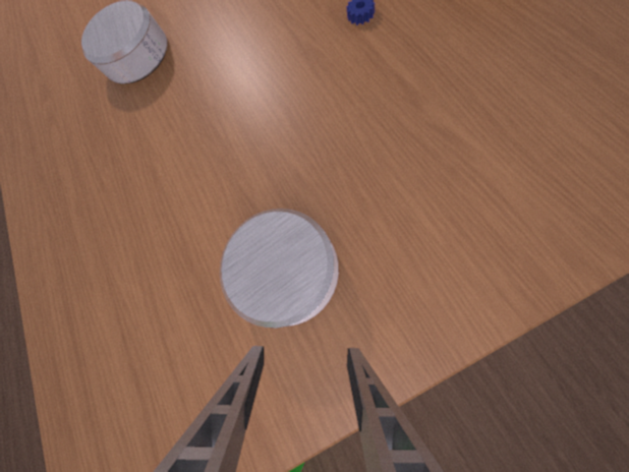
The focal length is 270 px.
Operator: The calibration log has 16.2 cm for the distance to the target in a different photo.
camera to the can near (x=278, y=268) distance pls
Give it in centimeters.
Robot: 18.8 cm
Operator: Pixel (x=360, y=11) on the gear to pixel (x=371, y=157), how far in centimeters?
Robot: 15.5 cm
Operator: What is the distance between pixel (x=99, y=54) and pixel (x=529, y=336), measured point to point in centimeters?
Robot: 117.8 cm
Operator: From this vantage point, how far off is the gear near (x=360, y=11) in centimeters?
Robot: 26.6 cm
